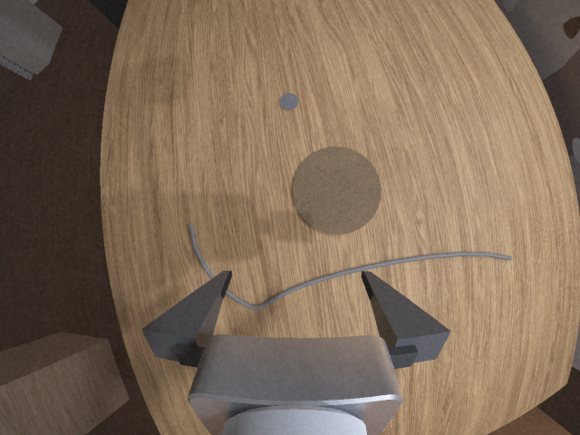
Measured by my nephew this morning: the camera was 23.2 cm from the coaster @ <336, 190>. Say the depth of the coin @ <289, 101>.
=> 24.3 cm
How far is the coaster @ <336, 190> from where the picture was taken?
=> 23.2 cm
